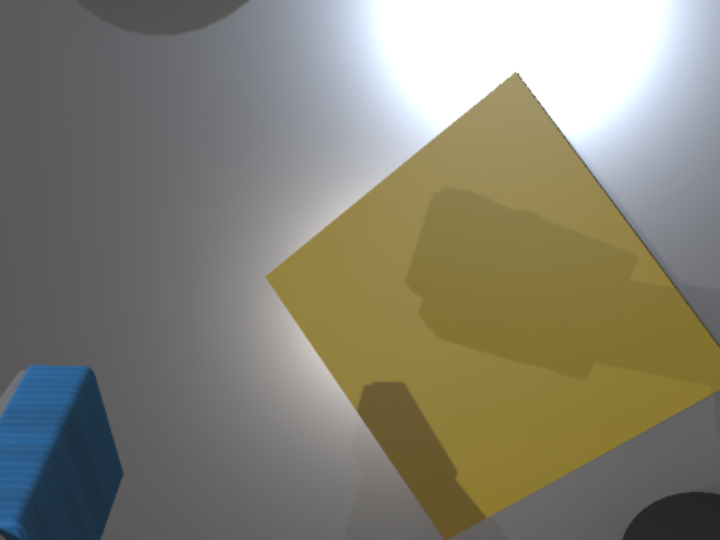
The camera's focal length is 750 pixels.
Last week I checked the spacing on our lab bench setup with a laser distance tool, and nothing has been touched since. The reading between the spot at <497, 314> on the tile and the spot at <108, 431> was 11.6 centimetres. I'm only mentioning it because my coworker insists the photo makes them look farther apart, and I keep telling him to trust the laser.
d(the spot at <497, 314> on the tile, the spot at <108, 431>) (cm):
11.6
